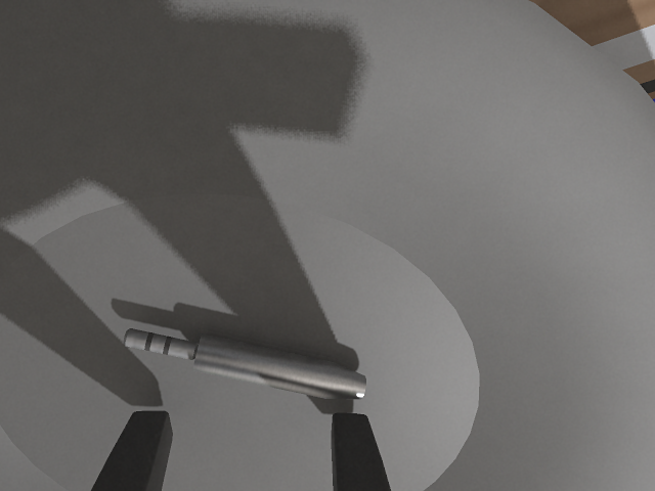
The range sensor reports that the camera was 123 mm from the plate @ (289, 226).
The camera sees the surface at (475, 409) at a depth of 158 mm.
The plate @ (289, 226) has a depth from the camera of 123 mm.
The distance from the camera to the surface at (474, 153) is 101 mm.
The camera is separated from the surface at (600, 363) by 133 mm.
